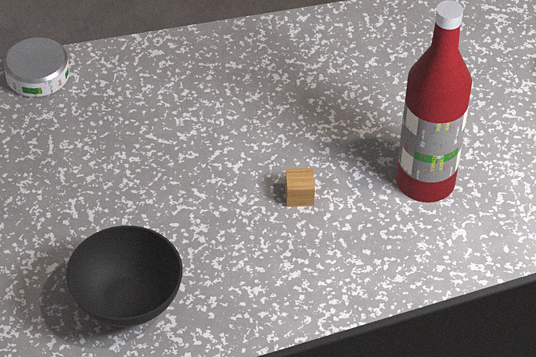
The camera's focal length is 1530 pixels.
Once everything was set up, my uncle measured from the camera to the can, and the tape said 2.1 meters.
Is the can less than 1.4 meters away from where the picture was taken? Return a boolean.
false

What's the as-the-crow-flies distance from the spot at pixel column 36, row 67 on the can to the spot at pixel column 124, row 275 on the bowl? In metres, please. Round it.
It comes to 0.4 meters.

